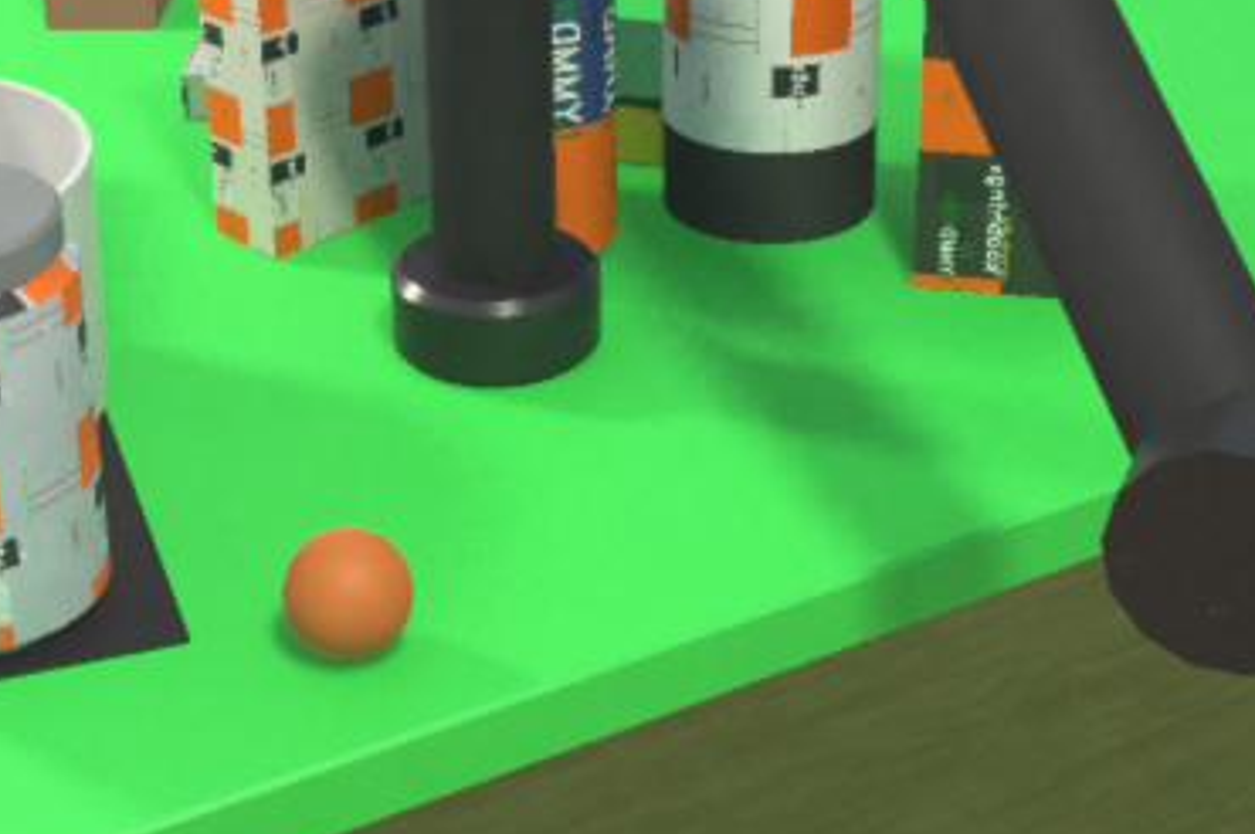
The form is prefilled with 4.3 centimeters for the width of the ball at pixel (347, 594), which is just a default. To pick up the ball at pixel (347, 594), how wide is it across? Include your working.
Distance ≈ 79.2 cm
Endpoints: (283, 593), (412, 593)
Size in the image = 412 - 283 = 129 px
Focal length ≈ 2670 px
Physical size = distance * size in the image / focal length = 79.2 * 129 / 2670 = 3.8 cm
